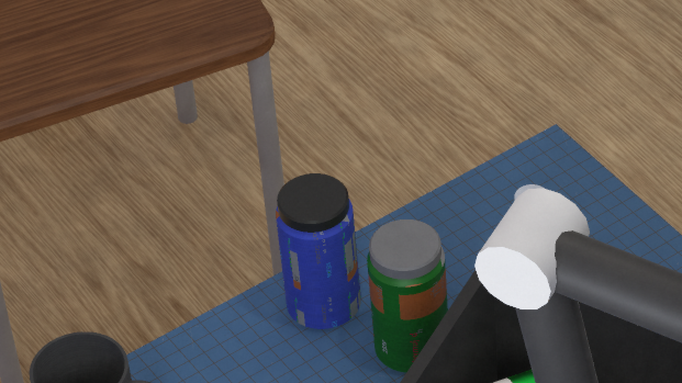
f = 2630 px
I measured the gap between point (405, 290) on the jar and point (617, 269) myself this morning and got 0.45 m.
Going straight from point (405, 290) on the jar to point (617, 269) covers 0.45 m.
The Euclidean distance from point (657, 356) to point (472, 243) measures 0.28 m.
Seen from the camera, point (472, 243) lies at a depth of 2.14 m.
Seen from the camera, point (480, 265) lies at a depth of 1.56 m.
